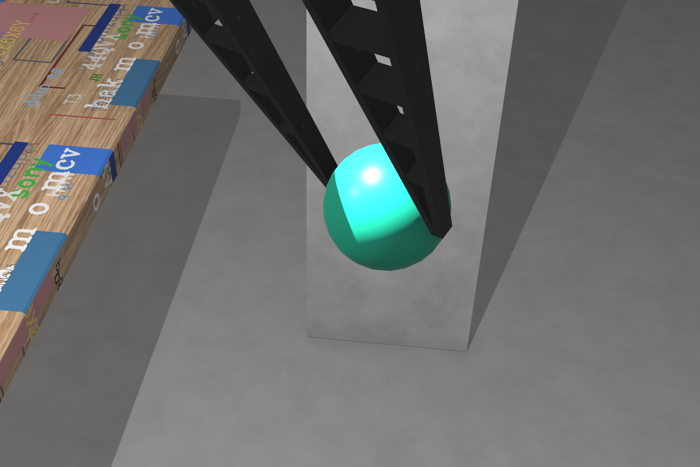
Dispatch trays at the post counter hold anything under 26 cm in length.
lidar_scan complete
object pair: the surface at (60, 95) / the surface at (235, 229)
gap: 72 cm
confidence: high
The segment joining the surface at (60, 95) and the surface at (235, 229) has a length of 72 cm.
